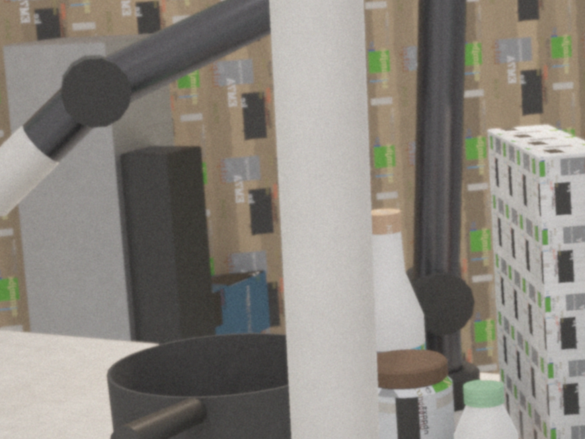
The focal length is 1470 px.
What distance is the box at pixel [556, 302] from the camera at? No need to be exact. About 117 centimeters from the camera.
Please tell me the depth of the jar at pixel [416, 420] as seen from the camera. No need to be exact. I'd estimate 116 centimeters.
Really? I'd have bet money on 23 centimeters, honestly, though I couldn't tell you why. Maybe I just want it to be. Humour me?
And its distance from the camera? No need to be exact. Roughly 116 centimeters from the viewpoint.
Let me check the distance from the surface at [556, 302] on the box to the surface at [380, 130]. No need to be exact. Roughly 249 centimeters.
